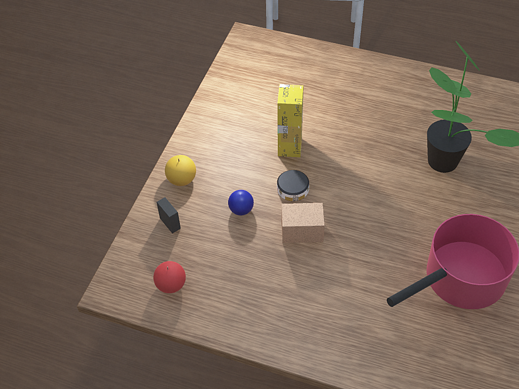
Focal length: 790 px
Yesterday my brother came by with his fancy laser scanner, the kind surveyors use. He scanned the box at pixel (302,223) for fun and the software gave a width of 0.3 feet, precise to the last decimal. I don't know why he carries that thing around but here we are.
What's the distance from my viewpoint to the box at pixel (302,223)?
5.6 feet
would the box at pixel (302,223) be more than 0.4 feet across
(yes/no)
no
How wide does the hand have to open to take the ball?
0.2 feet
